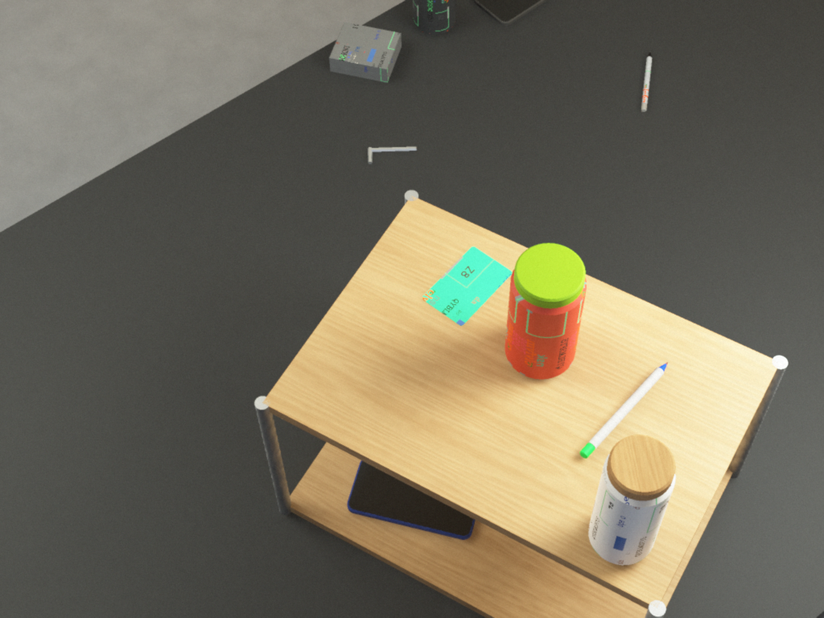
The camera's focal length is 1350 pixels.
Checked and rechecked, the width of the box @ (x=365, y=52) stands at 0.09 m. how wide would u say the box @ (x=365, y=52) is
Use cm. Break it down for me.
Physical size: about 9.0 cm (as stated)
No estimate is needed, so the answer is 9.0 cm.
